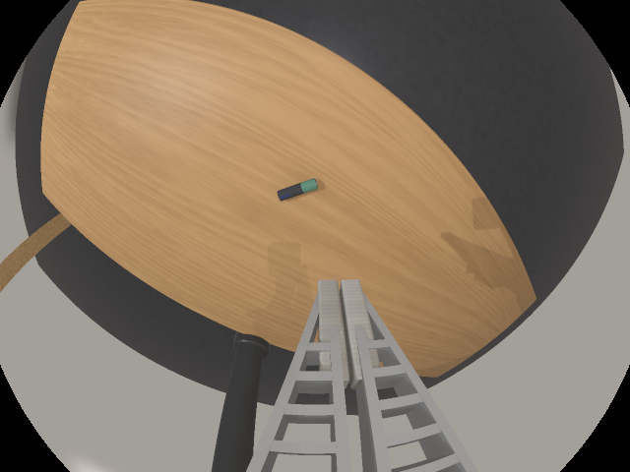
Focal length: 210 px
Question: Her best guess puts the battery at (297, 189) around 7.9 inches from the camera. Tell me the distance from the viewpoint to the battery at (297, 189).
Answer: It's 10 inches away.

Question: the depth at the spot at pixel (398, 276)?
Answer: I'd estimate 13.6 inches.

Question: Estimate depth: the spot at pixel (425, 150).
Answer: Somewhere near 9.4 inches.

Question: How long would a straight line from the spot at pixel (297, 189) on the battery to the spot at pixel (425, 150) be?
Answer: They're about 7 inches apart.

